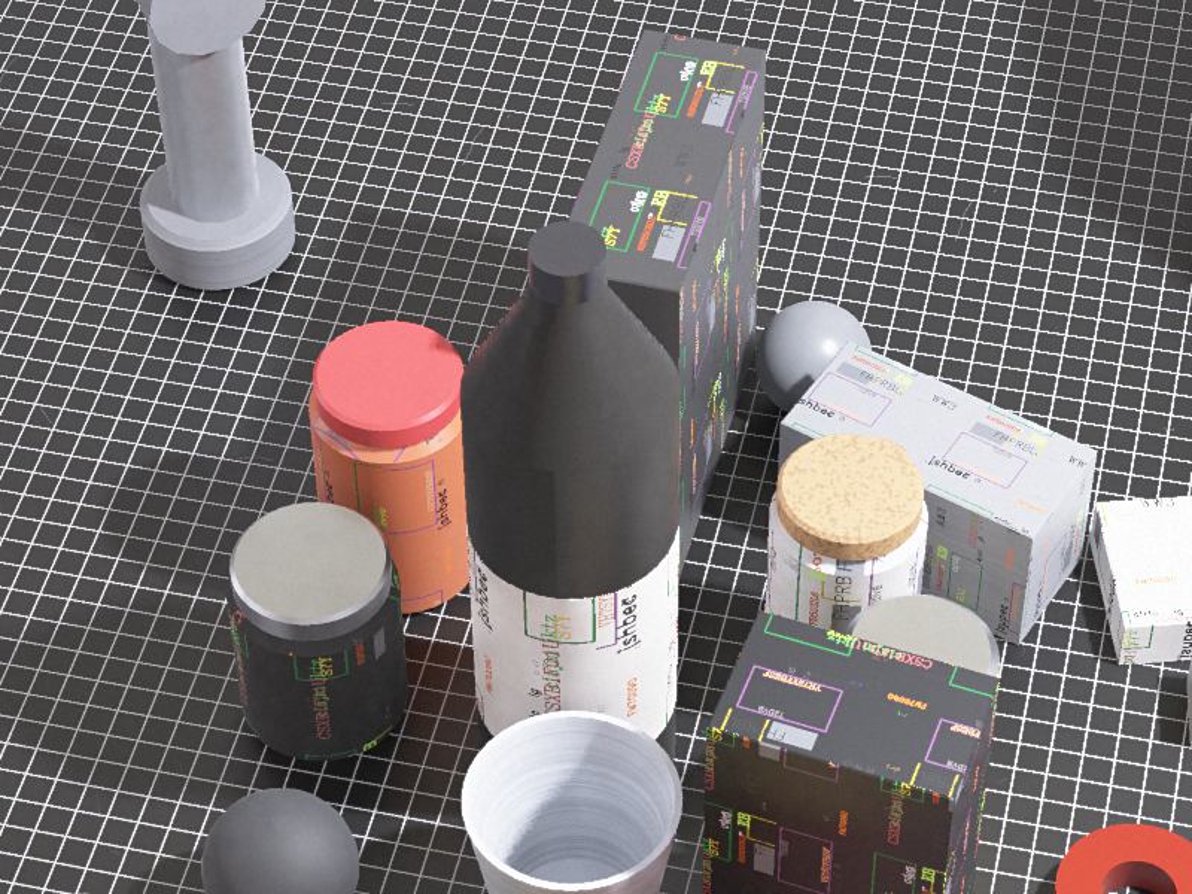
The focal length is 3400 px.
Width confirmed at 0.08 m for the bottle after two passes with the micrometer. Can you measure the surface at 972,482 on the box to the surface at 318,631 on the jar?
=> about 0.28 m
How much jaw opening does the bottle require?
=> 0.08 m
